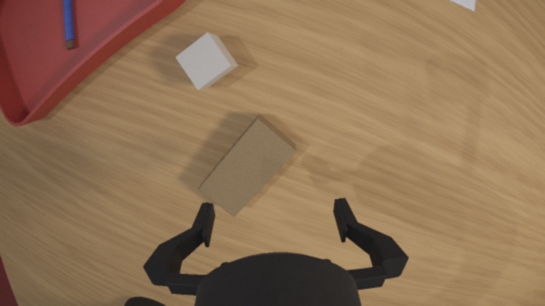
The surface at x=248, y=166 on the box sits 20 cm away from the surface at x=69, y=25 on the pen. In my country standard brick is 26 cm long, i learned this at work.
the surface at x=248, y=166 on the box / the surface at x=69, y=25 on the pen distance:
20 cm
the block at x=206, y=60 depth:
17 cm
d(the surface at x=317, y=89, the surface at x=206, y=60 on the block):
8 cm
